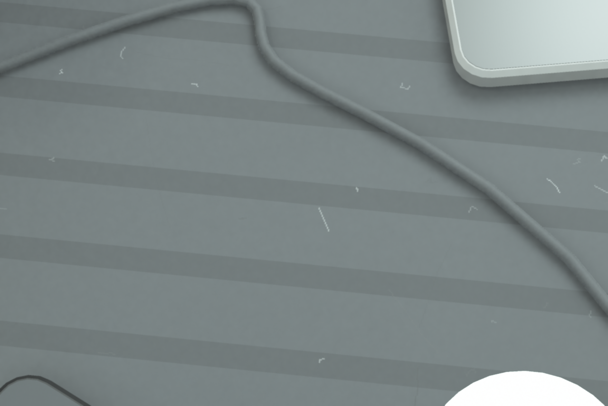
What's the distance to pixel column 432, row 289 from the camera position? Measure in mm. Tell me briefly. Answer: Close to 458 millimetres.
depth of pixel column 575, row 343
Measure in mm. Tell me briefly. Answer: Around 450 millimetres.
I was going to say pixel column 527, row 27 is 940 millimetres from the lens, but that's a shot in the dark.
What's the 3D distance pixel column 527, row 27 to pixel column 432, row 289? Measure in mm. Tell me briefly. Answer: Straight line: 89 millimetres.
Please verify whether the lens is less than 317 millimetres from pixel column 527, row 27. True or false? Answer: False.
